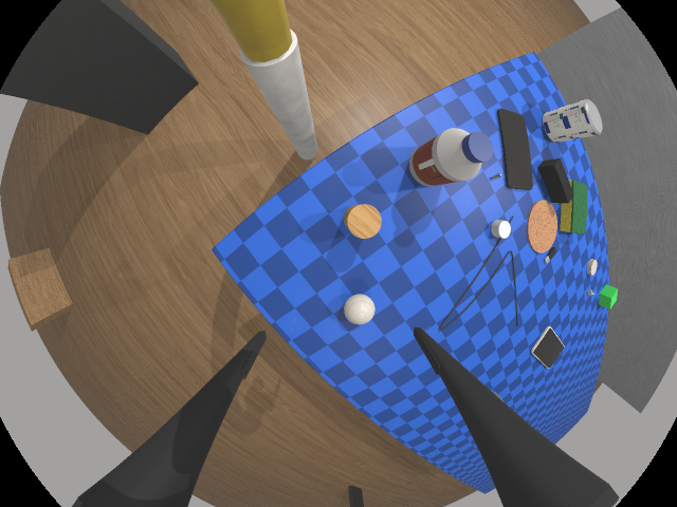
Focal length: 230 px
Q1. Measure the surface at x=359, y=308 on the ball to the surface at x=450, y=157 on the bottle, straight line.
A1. 0.21 m

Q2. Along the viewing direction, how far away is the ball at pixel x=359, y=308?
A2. 0.295 m

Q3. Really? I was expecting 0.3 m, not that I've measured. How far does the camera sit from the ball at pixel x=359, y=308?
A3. 0.295 m

